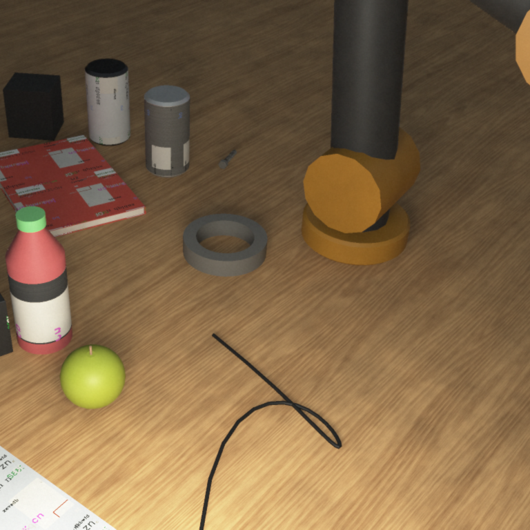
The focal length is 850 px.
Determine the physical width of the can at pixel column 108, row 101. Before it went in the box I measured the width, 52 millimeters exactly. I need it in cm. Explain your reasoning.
Real size = 5.2 cm (from the question)
So the width is 5.2 cm.
